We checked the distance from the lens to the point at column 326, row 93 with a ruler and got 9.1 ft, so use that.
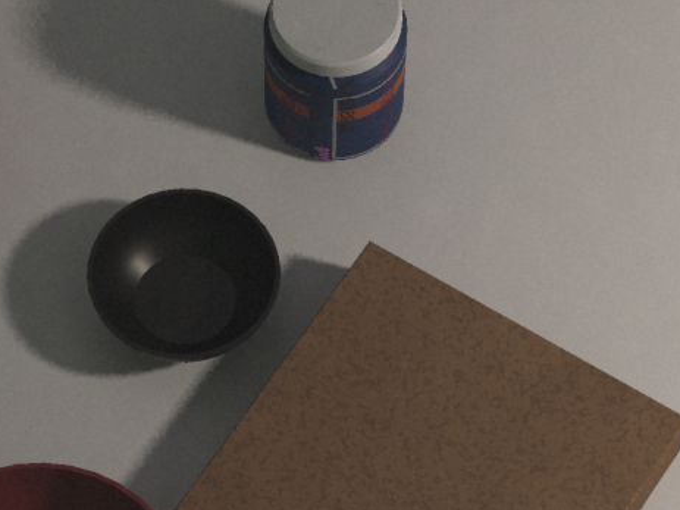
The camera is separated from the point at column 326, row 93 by 9.1 ft.
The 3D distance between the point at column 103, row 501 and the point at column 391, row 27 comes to 1.4 ft.
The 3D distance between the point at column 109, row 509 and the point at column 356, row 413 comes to 0.6 ft.
